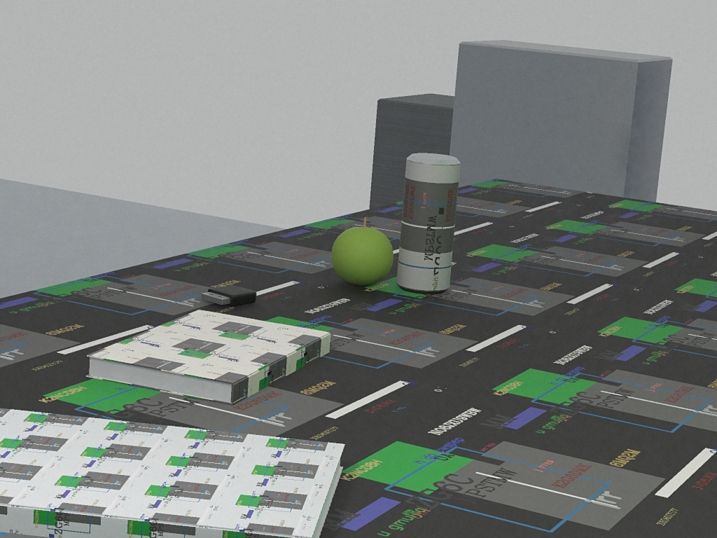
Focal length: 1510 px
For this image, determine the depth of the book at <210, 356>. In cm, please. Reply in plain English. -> The range from the camera to the book at <210, 356> is 114.6 cm.
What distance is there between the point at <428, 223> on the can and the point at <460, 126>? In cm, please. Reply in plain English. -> Measured in 3D, the distance from the point at <428, 223> on the can to the point at <460, 126> is 125.1 cm.
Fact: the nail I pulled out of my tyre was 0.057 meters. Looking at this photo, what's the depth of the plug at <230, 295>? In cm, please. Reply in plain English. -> The camera sees the plug at <230, 295> at a depth of 137.5 cm.
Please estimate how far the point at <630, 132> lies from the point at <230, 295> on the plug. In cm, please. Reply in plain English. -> The 3D distance between the point at <230, 295> on the plug and the point at <630, 132> comes to 133.2 cm.
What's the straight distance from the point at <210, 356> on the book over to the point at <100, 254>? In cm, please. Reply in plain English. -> The distance from the point at <210, 356> on the book to the point at <100, 254> is 454.1 cm.
